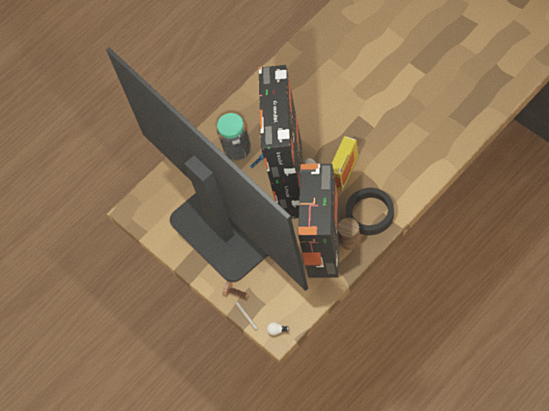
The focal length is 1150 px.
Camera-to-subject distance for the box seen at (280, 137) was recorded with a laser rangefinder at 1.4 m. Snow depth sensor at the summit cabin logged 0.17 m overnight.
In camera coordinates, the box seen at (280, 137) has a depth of 1.4 m.
